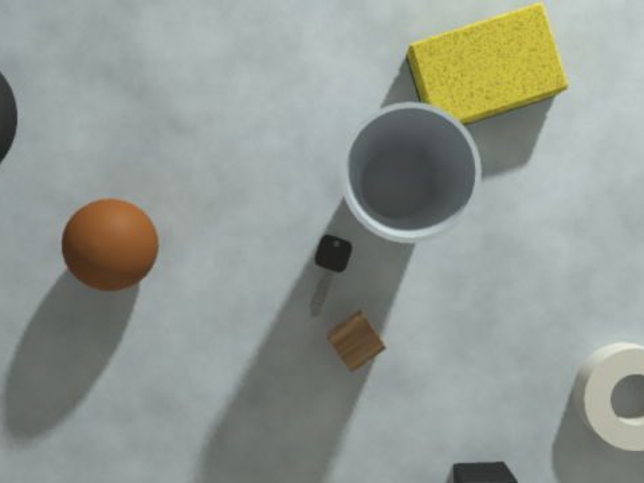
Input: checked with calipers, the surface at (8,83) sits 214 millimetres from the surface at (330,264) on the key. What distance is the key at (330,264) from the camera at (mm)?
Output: About 370 millimetres.
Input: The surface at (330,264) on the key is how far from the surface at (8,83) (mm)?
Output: 214 millimetres.
